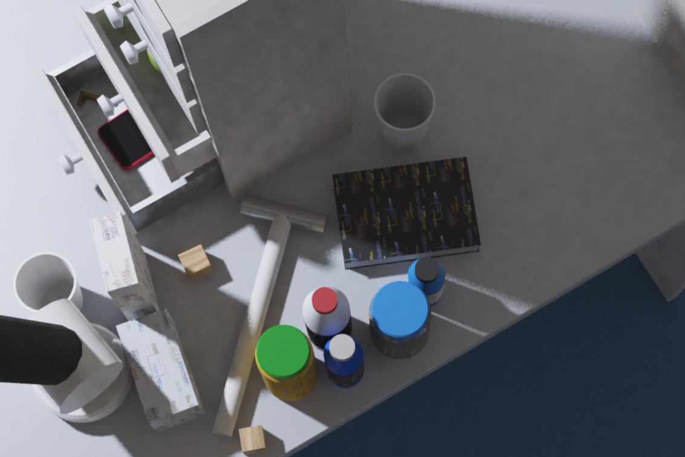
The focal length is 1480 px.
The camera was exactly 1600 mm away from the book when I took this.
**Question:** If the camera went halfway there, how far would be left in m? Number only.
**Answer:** 0.8

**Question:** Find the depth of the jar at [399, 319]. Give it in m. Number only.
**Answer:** 1.49

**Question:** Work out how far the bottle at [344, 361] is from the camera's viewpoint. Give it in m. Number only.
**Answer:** 1.47

